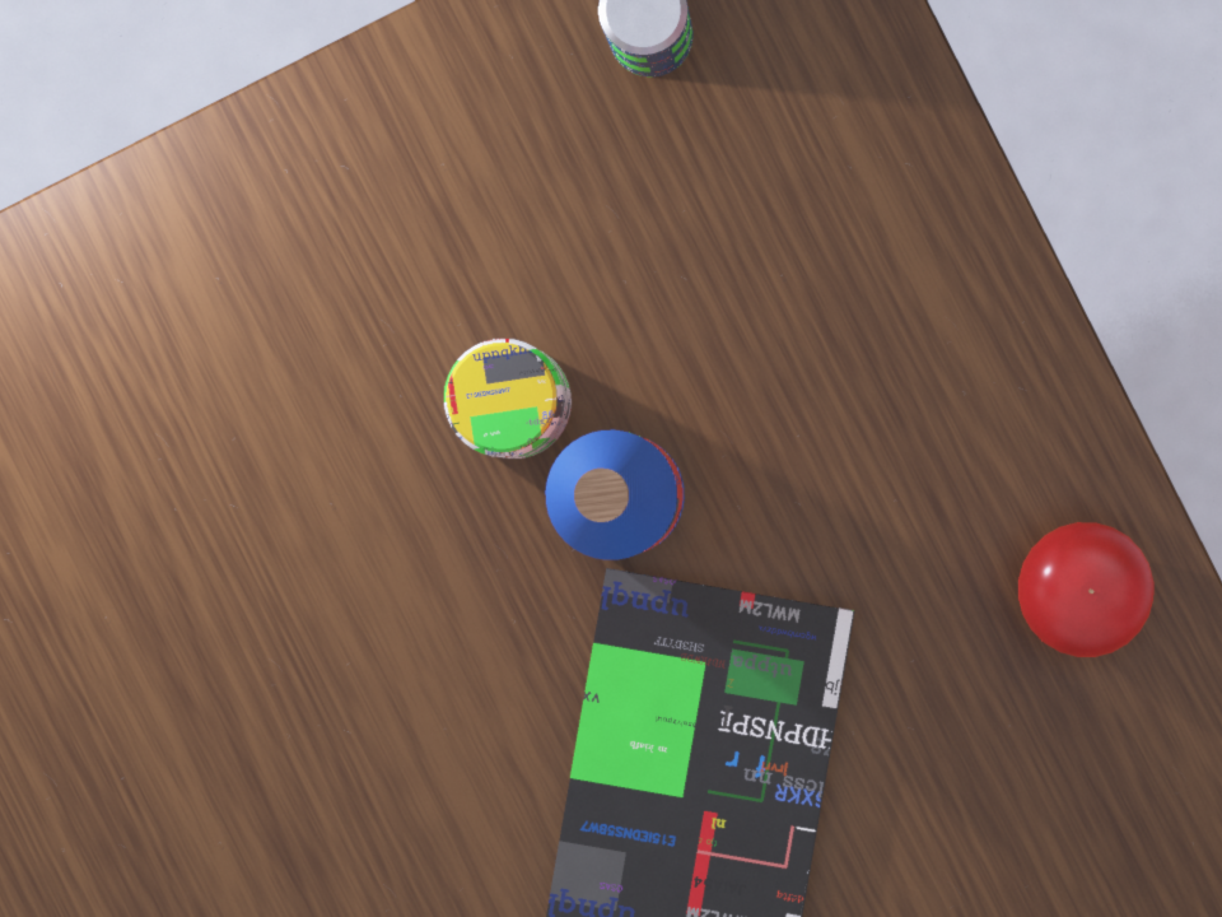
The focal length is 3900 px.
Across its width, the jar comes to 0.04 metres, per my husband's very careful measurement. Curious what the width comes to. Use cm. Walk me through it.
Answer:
Physical size = 4.0 cm, as given
No estimate is needed, so the answer is 4.0 cm.
